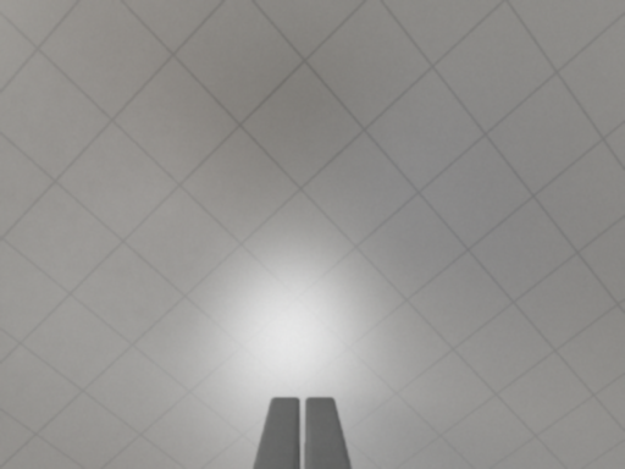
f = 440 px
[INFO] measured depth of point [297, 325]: 90 millimeters.
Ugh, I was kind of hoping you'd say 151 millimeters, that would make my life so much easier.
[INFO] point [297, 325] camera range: 90 millimeters.
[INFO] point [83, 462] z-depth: 97 millimeters.
